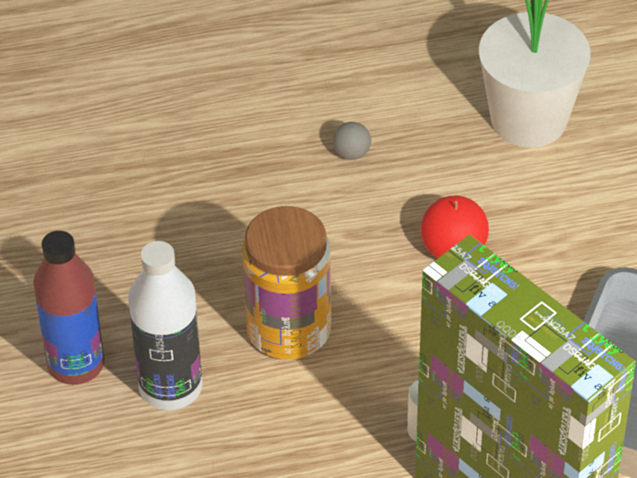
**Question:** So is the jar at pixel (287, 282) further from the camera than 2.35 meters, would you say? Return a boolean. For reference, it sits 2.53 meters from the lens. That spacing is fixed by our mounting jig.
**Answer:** True

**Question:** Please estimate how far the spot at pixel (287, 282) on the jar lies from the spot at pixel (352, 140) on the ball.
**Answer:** 0.32 meters

